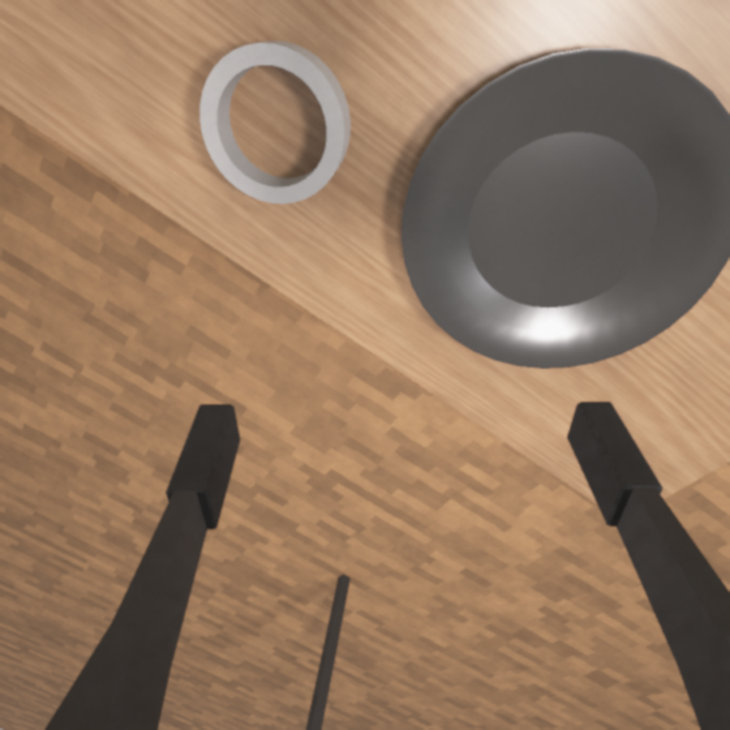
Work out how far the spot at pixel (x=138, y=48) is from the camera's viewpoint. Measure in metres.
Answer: Around 0.359 m
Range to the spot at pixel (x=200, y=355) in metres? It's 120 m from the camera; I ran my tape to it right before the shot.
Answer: Roughly 1.393 m. The 120 m figure must have the wrong number or unit.
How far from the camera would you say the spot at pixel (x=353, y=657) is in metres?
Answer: Around 2.172 m
